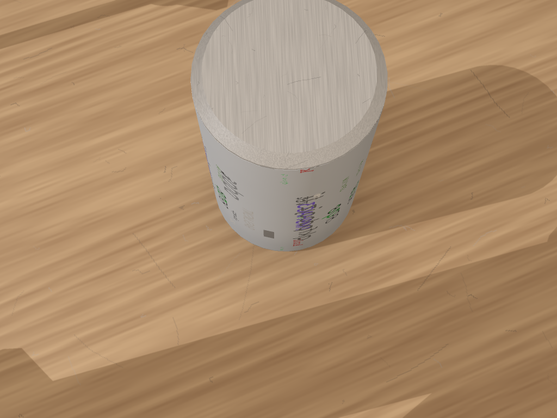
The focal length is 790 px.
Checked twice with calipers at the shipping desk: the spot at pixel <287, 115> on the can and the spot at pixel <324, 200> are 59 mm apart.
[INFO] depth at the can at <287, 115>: 294 mm.
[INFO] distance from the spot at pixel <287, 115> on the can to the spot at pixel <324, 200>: 59 mm.
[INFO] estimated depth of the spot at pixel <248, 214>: 364 mm.
